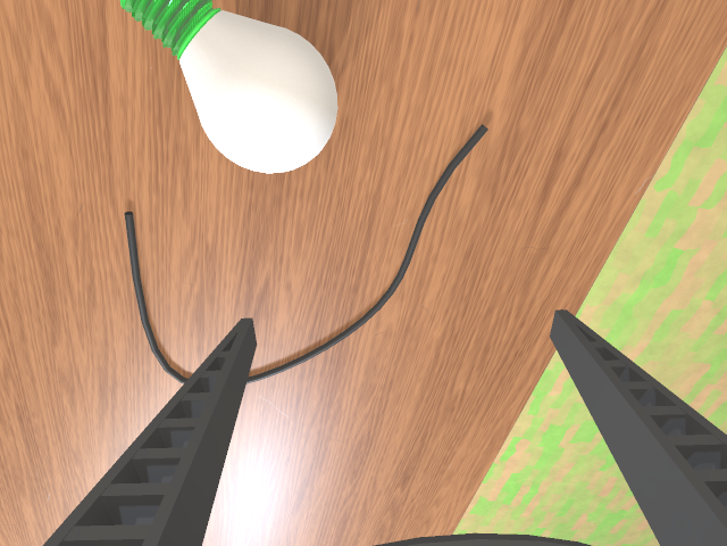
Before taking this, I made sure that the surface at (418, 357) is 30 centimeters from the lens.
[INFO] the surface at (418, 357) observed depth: 30 centimeters
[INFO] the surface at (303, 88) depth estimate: 16.5 centimeters
